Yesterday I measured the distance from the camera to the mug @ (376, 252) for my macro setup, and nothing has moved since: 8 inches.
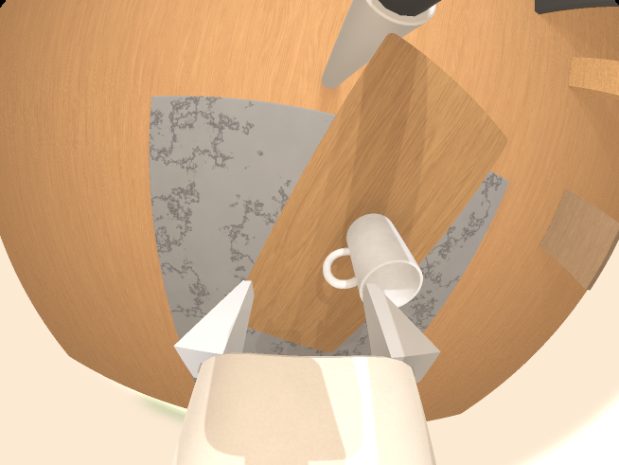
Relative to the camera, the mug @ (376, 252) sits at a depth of 8 inches.
